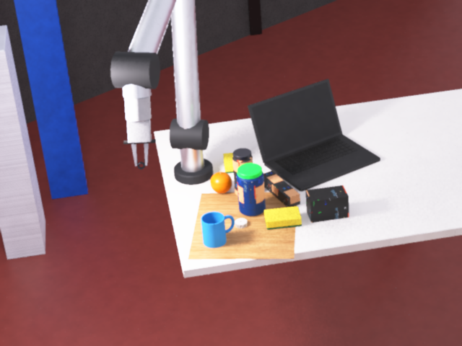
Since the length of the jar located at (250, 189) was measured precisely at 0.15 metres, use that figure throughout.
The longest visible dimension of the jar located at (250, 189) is 0.15 metres.
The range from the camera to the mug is 2.7 metres.
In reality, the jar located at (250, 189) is 0.08 metres wide.
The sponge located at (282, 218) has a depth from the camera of 2.78 metres.
